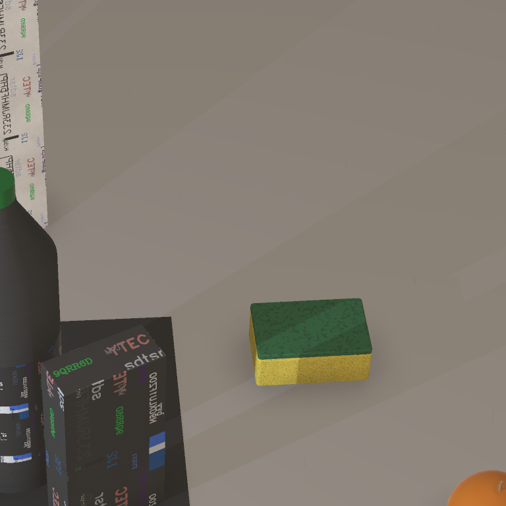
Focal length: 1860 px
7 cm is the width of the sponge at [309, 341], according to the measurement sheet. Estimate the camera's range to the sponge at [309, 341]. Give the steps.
Actual span = 7.0 cm (your figure)
Opposite edges: (308, 301), (312, 382)
Span in the image = √((312 - 308)² + (382 - 301)²) = 81 px
Depth = focal length · actual span / span in the image = 1860 · 7.0 / 81 = 160.7 cm
